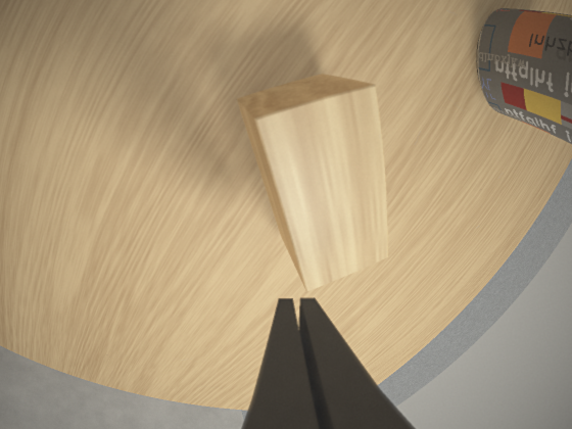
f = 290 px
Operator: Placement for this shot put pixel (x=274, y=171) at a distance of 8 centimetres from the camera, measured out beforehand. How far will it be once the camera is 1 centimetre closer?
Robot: 7 centimetres
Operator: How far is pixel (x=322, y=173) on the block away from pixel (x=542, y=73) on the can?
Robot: 12 centimetres
